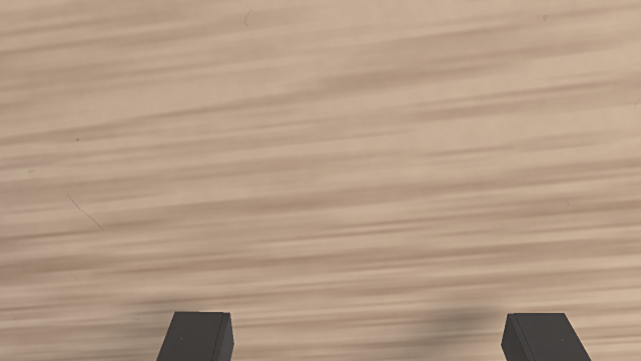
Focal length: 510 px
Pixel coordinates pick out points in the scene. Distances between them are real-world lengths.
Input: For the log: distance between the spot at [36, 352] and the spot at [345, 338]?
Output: 0.109 m
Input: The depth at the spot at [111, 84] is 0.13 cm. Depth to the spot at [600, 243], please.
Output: 0.147 m
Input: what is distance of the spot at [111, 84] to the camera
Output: It looks closer to 0.13 m, so I'd double-check that 0.13 cm.
